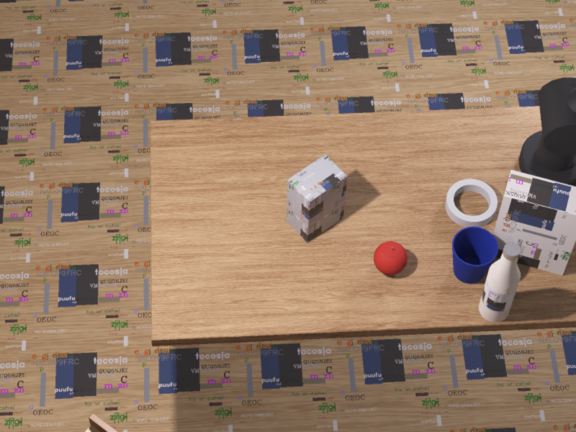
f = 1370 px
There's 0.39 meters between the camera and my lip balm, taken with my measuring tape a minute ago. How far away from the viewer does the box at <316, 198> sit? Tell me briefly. Along the camera's viewing axis, the box at <316, 198> is 2.64 meters out.
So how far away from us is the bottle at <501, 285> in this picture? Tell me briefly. In camera coordinates, the bottle at <501, 285> has a depth of 2.56 meters.
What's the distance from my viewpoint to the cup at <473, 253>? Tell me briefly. Relative to the camera, the cup at <473, 253> sits at a depth of 2.74 meters.
